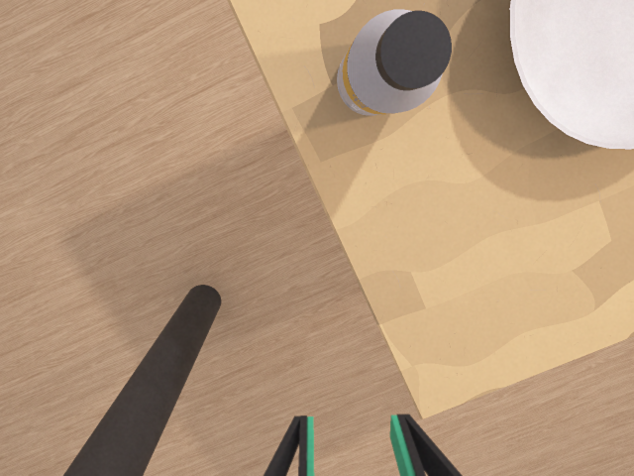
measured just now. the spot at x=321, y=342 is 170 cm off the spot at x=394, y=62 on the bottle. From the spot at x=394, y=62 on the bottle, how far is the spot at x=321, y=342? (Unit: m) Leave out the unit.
1.7

